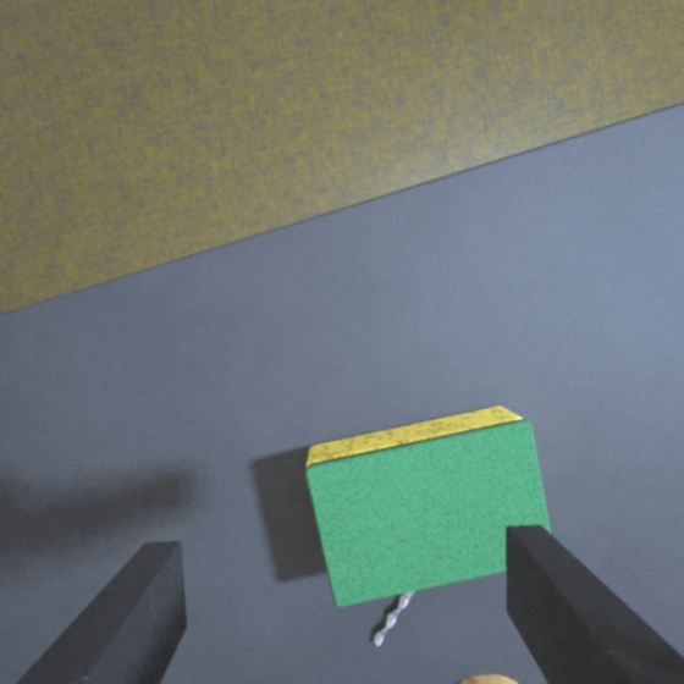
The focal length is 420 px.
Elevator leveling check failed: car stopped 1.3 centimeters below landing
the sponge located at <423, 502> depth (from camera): 19.5 centimeters
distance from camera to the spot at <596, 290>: 22.3 centimeters
